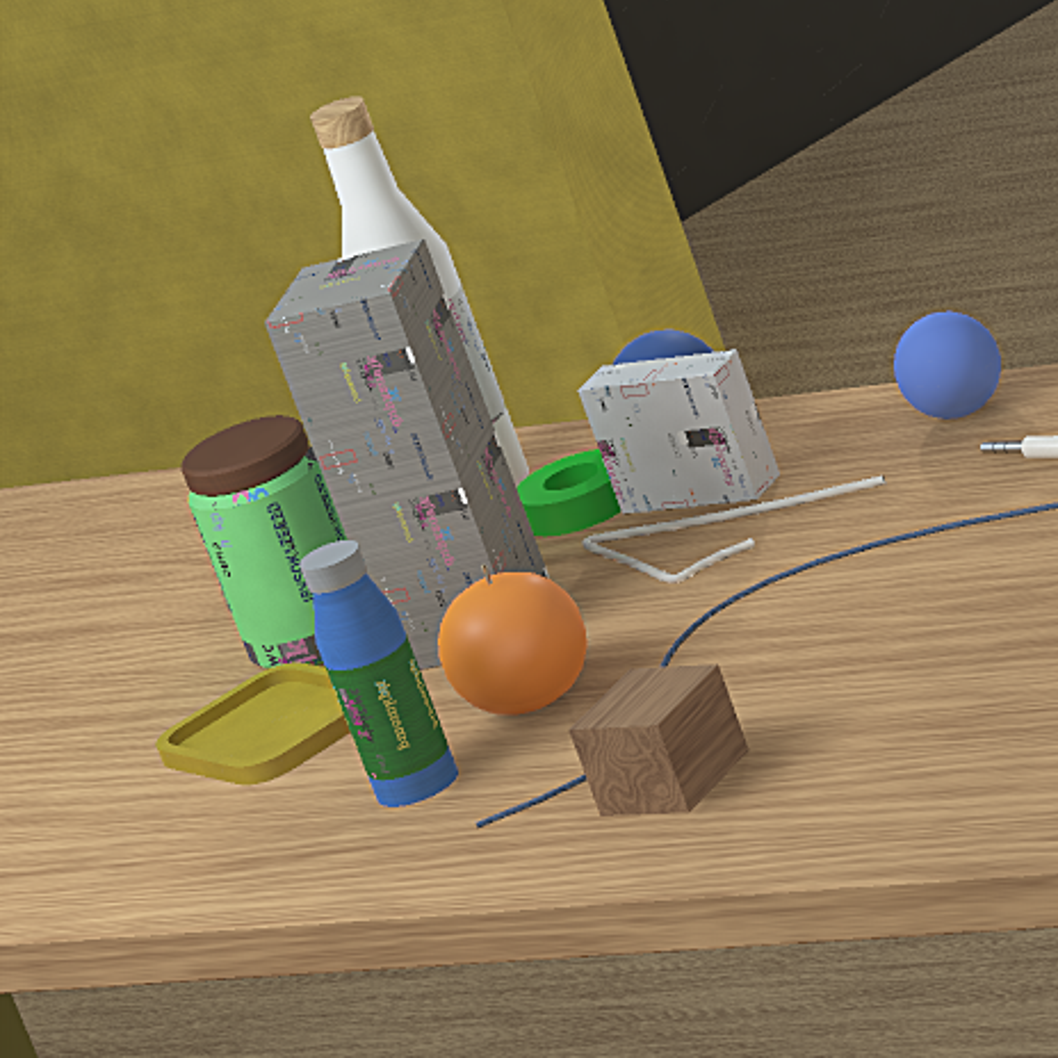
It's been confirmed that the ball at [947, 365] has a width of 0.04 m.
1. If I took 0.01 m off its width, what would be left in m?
0.03 m
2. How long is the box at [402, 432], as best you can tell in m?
0.13 m
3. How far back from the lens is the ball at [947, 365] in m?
2.12 m
